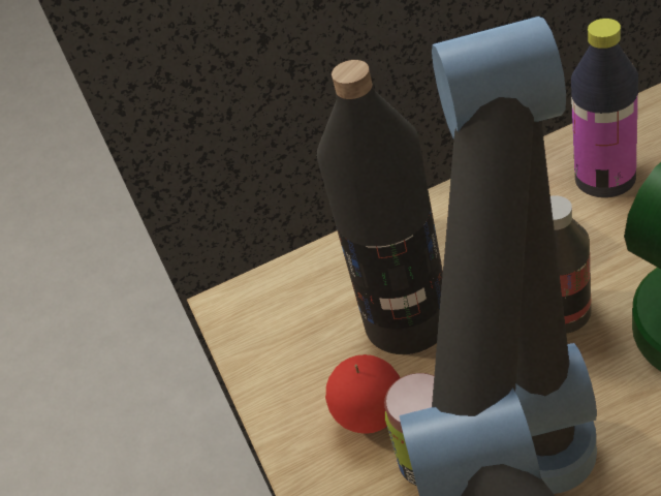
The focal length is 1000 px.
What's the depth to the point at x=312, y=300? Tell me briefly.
Estimated at 1055 mm.

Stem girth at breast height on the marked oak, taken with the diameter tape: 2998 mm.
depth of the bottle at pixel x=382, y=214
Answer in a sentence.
It's roughly 844 mm from the lens.

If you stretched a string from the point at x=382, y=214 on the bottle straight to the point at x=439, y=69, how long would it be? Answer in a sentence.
It's about 223 mm.

